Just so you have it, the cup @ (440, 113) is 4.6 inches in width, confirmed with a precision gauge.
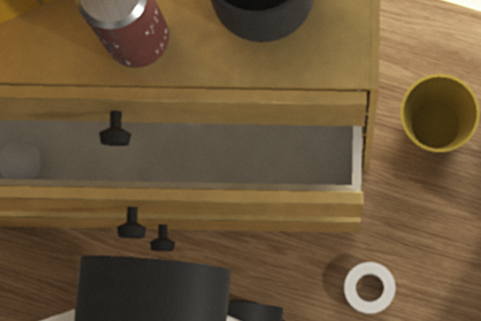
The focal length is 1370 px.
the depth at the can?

About 53.6 inches

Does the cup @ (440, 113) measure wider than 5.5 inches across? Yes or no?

No

